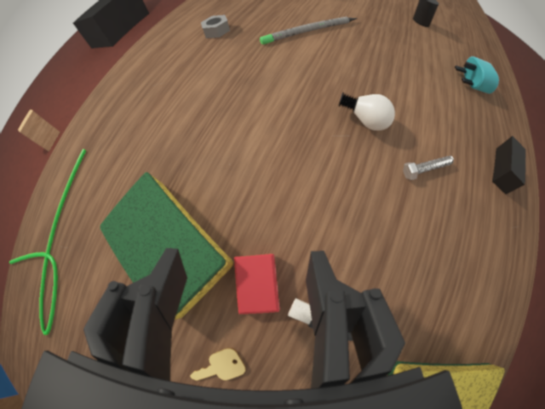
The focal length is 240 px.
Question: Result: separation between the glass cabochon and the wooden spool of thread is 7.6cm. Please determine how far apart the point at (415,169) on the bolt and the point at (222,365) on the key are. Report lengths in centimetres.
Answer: Roughly 20cm.

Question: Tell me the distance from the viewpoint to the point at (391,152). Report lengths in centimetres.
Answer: 17.4cm or so.

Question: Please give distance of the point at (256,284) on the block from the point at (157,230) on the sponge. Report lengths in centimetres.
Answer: roughly 7.4cm

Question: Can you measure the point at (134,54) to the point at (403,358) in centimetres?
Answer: Looks like 45.6cm.

